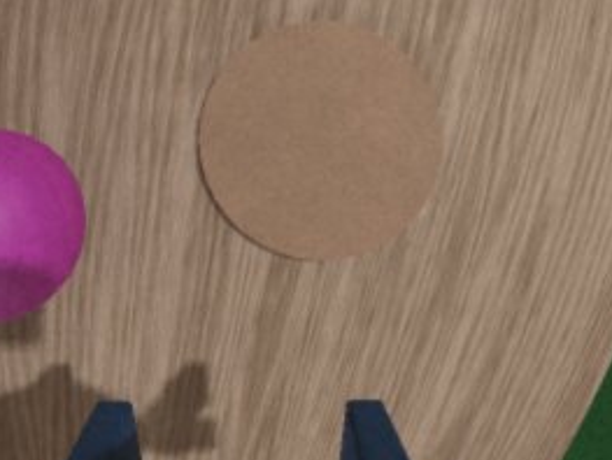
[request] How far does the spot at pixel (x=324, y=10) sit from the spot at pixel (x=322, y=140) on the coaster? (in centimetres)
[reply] 5 centimeters
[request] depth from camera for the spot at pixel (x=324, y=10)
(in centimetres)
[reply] 18.9 centimeters
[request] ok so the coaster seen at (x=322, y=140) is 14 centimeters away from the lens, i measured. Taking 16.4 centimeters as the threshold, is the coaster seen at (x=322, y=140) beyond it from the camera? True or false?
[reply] false
